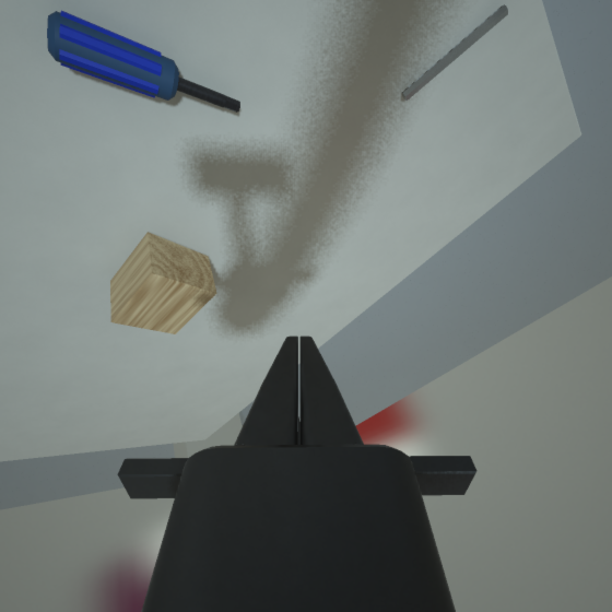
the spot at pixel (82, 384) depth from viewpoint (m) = 0.445
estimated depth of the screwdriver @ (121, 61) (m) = 0.178
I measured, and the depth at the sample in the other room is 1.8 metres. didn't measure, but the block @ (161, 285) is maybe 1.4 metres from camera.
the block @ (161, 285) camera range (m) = 0.277
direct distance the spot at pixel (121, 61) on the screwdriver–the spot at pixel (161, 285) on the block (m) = 0.15
